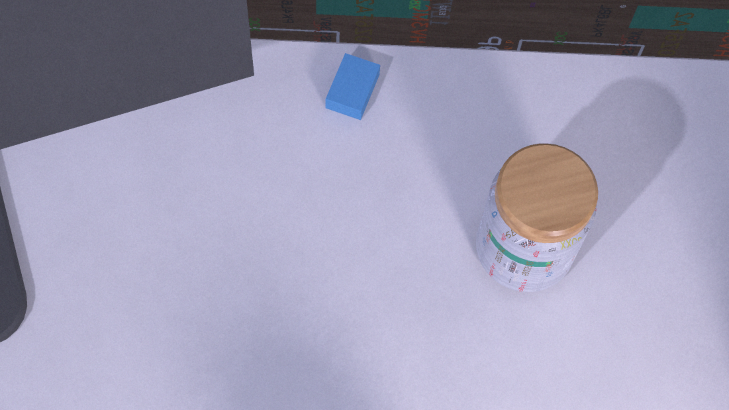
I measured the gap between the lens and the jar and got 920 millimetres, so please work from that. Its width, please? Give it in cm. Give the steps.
Depth ≈ 92.0 cm (as stated)
Opposite edges: (488, 193), (582, 240)
Apparent size = √((582 - 488)² + (240 - 193)²) = 105 px
Focal length ≈ 1310 px
Real size = depth × apparent size / focal length = 92.0 × 105 / 1310 = 7.4 cm
